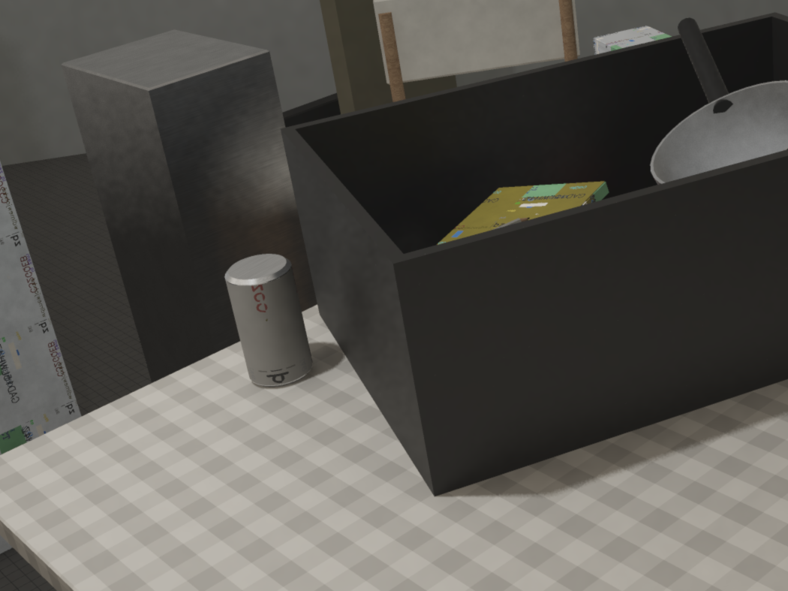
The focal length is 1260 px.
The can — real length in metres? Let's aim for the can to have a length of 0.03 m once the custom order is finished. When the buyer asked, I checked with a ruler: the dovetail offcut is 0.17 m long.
roughly 0.13 m
